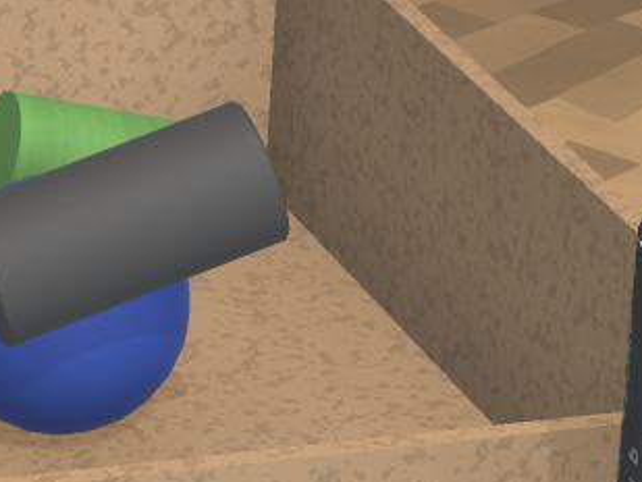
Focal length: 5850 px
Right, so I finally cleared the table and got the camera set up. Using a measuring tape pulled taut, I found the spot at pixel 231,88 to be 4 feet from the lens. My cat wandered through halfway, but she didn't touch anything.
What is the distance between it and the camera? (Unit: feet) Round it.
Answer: 4 feet
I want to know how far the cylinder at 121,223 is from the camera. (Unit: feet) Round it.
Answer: 3 feet
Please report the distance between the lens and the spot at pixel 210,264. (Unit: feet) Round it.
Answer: 4 feet
